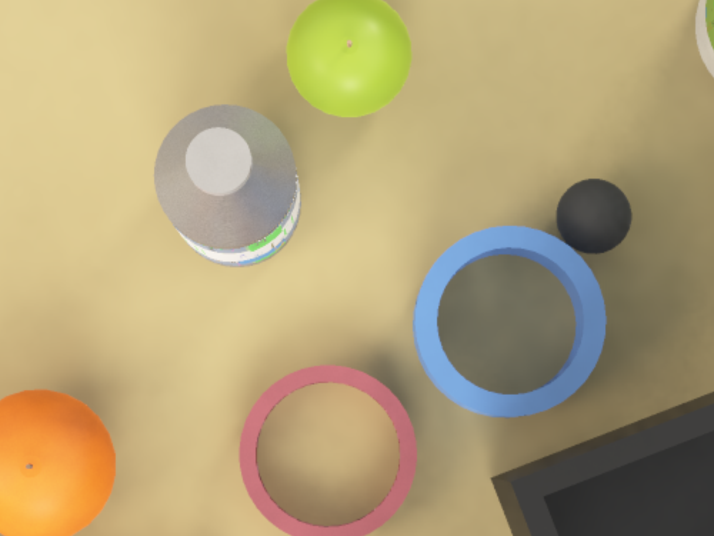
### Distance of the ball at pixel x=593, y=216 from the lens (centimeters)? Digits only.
137

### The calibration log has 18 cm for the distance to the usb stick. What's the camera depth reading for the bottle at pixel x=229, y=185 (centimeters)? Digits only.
119

